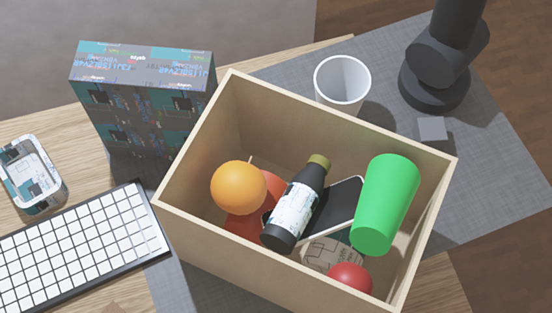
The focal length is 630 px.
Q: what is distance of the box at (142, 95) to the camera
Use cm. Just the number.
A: 80.3
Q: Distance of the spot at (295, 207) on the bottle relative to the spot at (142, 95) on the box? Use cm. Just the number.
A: 24.5
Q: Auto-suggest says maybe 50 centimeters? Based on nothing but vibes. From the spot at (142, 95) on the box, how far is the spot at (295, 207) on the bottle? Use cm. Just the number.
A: 24.5
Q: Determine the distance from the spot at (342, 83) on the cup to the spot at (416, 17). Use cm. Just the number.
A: 22.5
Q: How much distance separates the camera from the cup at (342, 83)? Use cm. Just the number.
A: 97.7
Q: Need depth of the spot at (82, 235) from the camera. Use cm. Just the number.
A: 90.6
